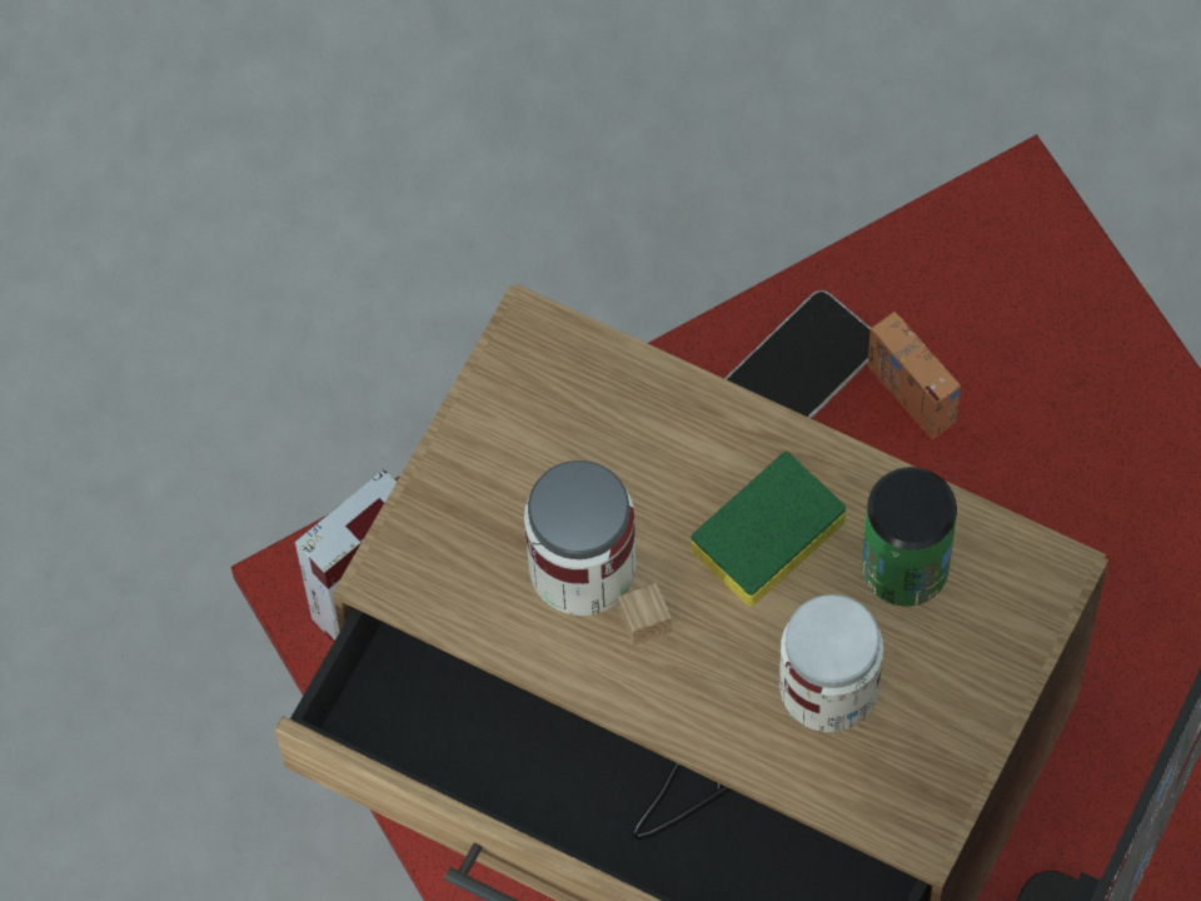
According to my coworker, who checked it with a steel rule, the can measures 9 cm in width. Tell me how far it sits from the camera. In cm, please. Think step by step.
Physical size ≈ 9.0 cm, as given
Edge pixels: (864, 532), (953, 540)
Size in the image = √((953 − 864)² + (540 − 532)²) = 89 px
Focal length ≈ 4520 px
Depth = focal length × physical size / size in the image = 4520 × 9.0 / 89 = 457.1 cm
